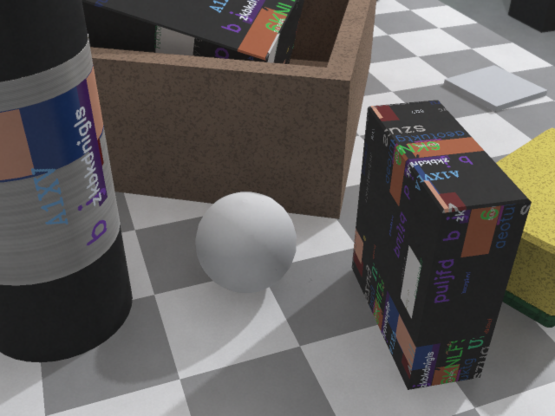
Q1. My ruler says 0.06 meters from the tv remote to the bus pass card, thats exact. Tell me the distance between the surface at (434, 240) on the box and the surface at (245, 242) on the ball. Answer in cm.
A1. 8.1

